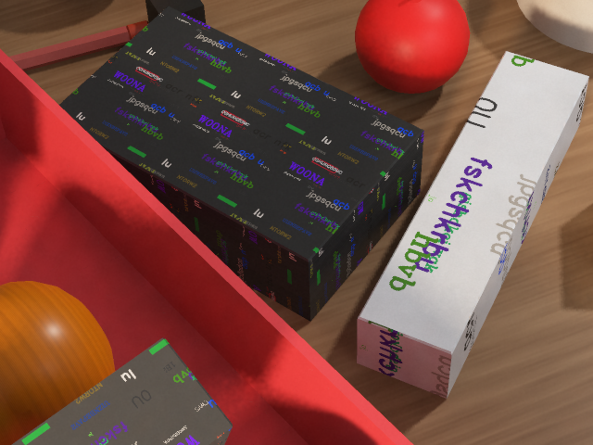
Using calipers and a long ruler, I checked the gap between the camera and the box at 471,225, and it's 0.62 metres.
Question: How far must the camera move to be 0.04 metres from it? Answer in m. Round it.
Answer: 0.58 metres

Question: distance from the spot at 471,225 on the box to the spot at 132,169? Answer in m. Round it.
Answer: approximately 0.16 metres

